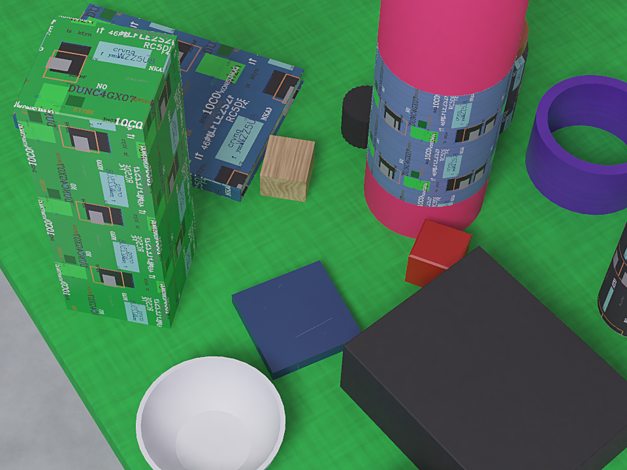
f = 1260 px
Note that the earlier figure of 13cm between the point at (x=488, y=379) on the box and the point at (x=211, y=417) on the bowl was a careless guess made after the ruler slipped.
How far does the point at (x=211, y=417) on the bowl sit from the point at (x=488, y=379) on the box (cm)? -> approximately 17.9cm
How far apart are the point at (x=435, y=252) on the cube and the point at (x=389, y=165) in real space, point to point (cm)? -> approximately 6.6cm
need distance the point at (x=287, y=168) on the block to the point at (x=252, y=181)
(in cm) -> approximately 3.5cm
